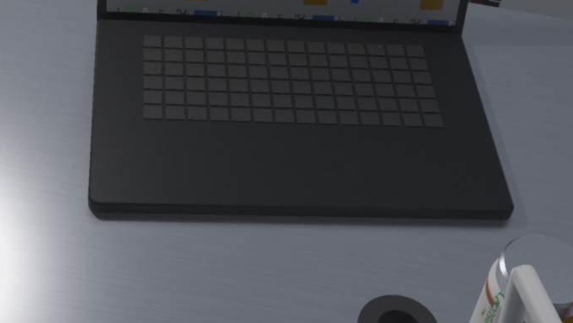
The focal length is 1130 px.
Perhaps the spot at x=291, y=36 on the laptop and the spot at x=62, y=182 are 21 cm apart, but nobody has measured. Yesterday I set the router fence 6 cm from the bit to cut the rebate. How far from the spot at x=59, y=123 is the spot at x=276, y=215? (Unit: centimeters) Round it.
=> 21 cm.
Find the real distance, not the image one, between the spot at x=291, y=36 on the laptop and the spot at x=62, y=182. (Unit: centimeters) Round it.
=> 27 cm.
